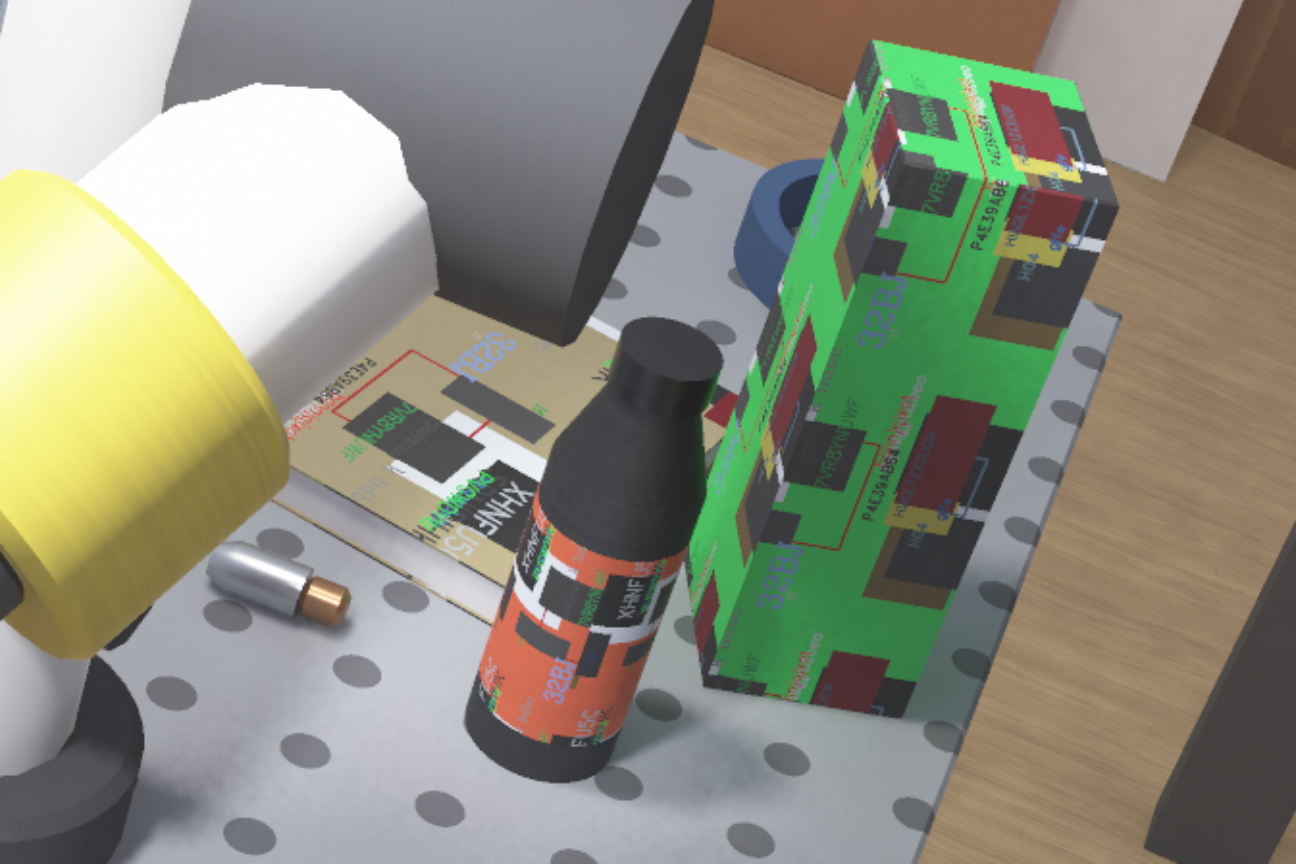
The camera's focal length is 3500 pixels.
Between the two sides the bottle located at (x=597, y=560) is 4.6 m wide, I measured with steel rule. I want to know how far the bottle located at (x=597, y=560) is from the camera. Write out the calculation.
4.6 m can't be right, so I'll go by the picture.
Actual span: about 4.6 cm
Opposite edges: (525, 522), (676, 575)
Span in the image = sqrt((676 - 525)^2 + (575 - 522)^2) = 160 px
Depth = focal length * actual span / span in the image = 3500 * 4.6 / 160 = 100.6 cm
